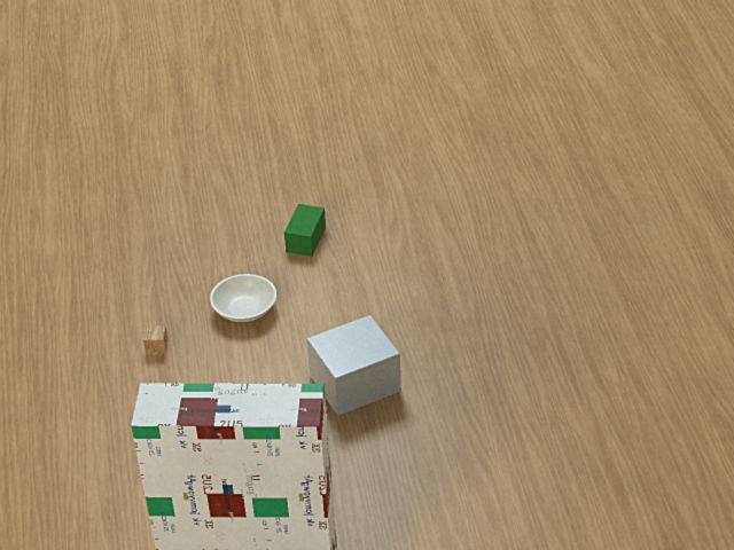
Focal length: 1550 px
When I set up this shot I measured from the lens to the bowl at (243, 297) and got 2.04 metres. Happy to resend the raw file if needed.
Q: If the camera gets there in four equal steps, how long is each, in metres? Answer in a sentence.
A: That would be 0.51 metres.
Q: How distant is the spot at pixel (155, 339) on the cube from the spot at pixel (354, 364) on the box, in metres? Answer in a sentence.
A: It comes to 0.27 metres.
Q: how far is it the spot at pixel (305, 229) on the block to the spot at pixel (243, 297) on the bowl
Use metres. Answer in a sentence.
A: I get 0.13 metres.
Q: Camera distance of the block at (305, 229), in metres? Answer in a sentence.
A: That's 2.09 metres.
